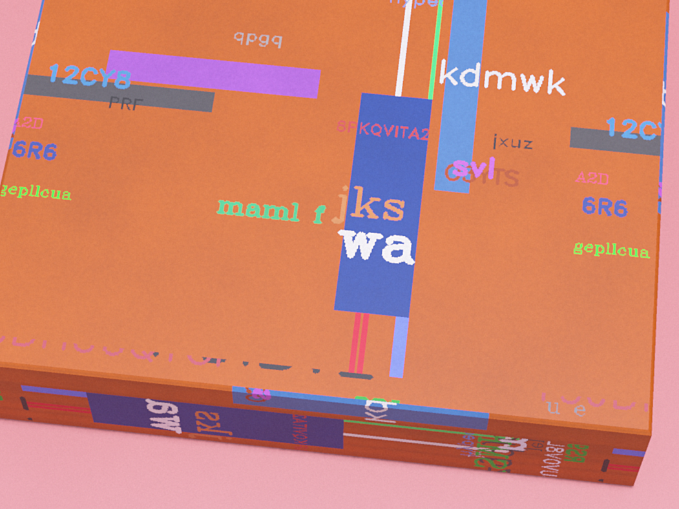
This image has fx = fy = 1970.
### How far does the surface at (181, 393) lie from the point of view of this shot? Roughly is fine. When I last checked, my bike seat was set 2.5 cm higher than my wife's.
I'd say 39 cm.

